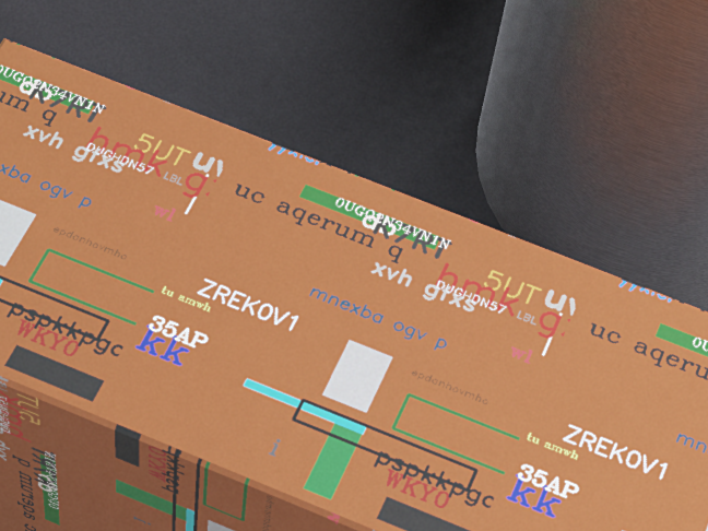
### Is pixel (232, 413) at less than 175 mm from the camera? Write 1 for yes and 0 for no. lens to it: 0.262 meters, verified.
0

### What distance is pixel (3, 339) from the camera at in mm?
265

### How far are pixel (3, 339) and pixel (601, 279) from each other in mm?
75

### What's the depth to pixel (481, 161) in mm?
364

